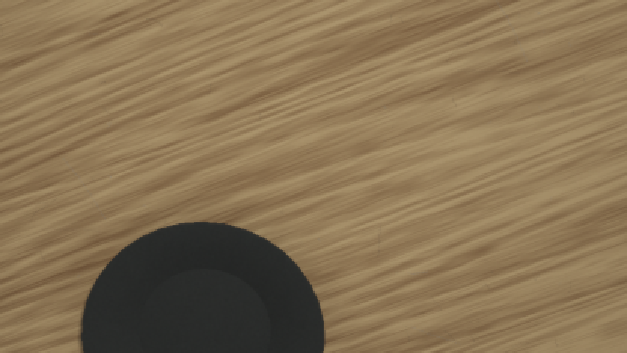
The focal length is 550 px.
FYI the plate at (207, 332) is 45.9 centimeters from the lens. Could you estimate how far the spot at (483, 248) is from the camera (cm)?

48.1 centimeters

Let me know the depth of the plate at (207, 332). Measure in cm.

45.9 centimeters

